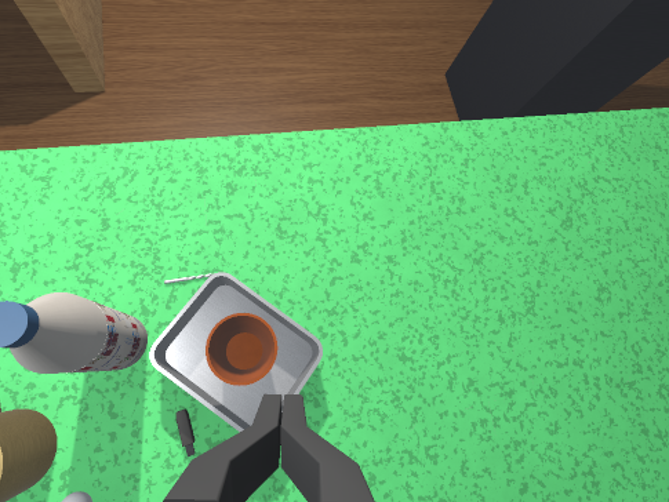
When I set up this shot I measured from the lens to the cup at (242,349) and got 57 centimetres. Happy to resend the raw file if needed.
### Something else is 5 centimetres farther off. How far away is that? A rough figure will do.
62 centimetres

